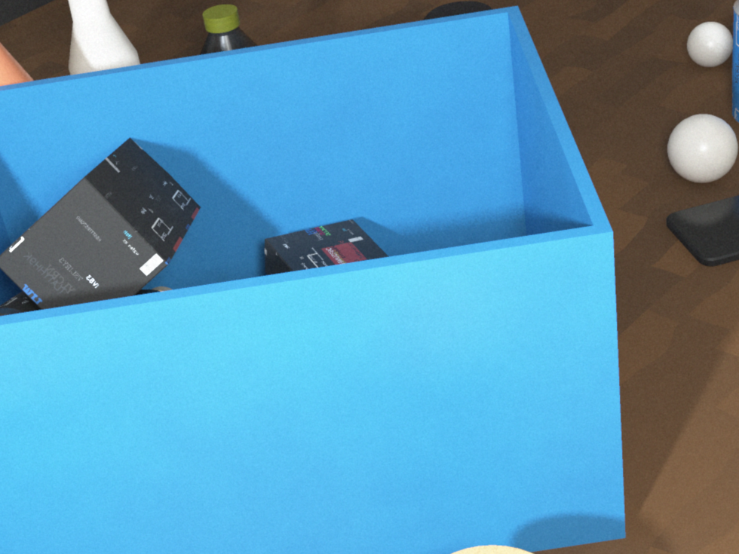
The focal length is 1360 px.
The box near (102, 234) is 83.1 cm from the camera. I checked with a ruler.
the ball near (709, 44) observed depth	131.2 cm.
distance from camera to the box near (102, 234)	83.1 cm.
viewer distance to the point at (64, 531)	80.5 cm.
